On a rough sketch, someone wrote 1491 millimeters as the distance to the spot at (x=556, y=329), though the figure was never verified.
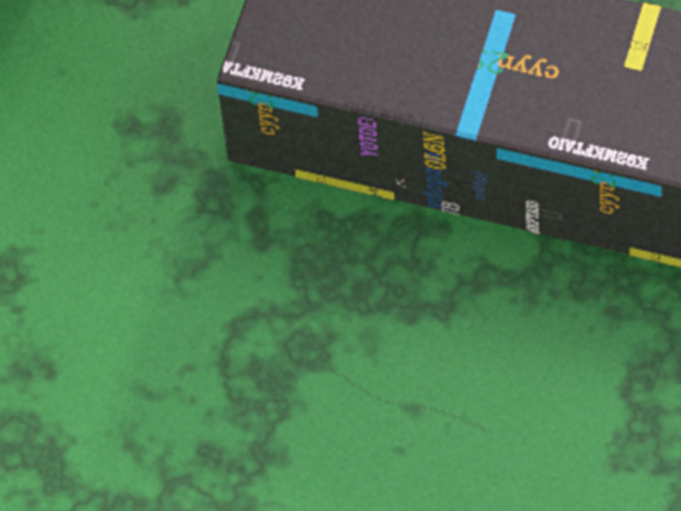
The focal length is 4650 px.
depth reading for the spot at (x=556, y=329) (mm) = 1048
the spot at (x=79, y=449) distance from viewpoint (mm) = 1039
